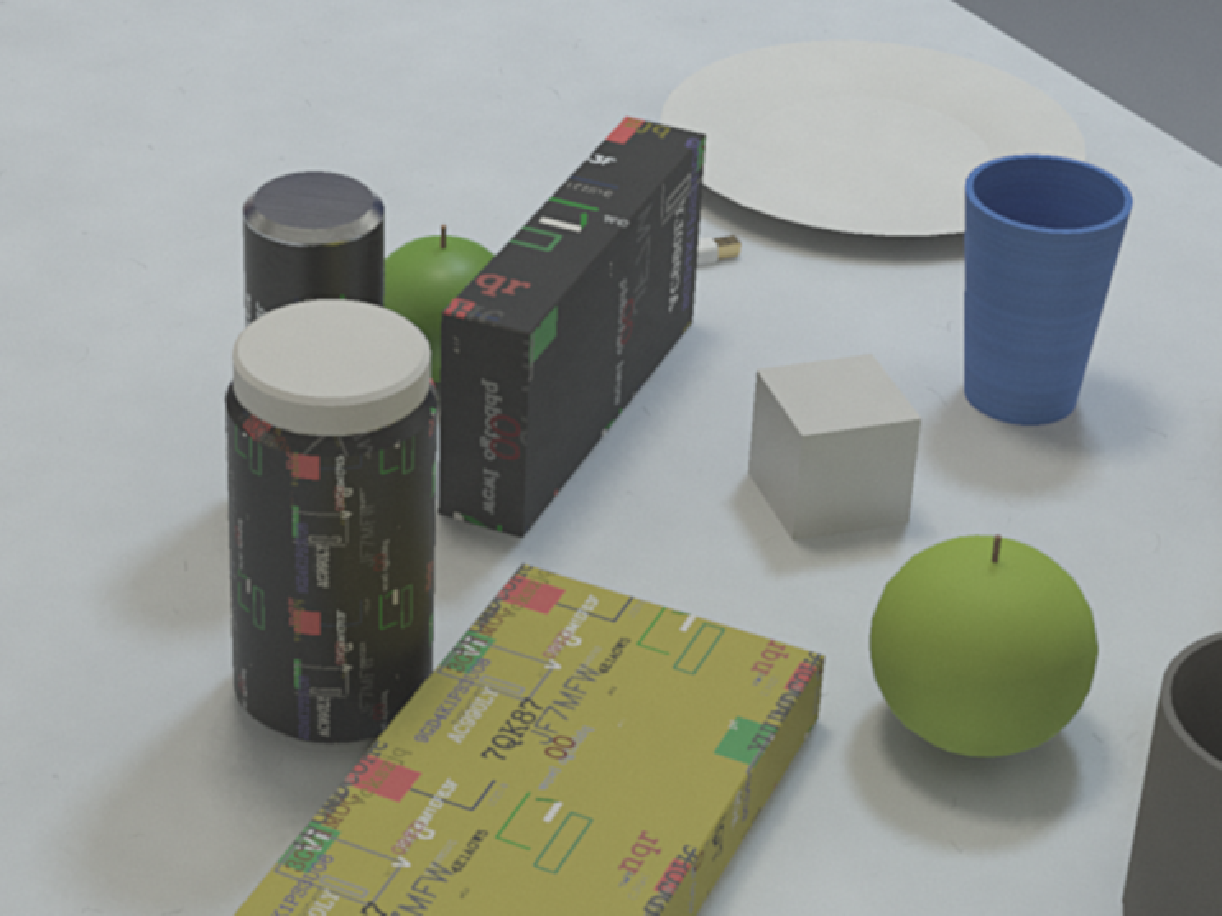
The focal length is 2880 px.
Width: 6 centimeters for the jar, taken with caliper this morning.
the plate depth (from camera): 121 centimeters.
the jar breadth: 6 centimeters.
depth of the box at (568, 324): 95 centimeters.
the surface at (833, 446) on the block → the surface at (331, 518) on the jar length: 21 centimeters.
